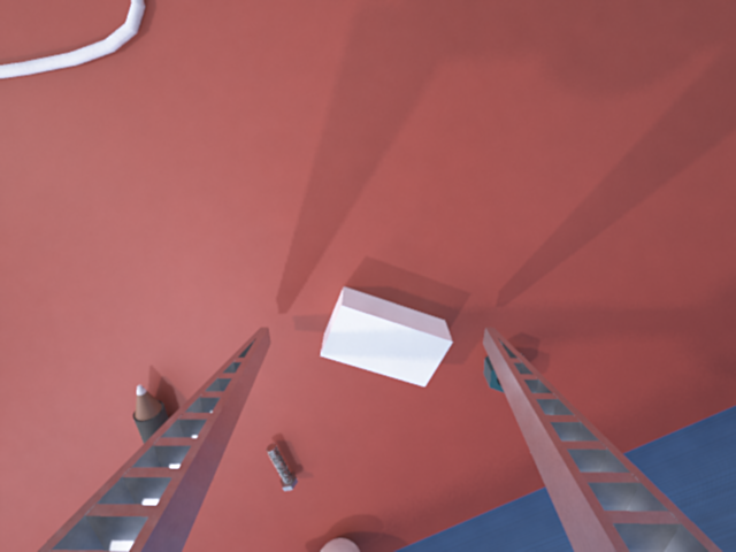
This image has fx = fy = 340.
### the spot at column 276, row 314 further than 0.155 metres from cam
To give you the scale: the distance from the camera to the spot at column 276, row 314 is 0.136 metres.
no

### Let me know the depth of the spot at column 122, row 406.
0.159 metres

